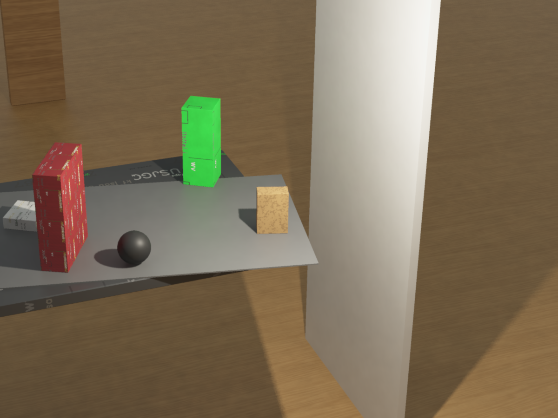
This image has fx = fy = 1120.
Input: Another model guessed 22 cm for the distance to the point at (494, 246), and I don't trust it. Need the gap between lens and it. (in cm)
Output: 357
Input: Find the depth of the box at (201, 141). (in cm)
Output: 249
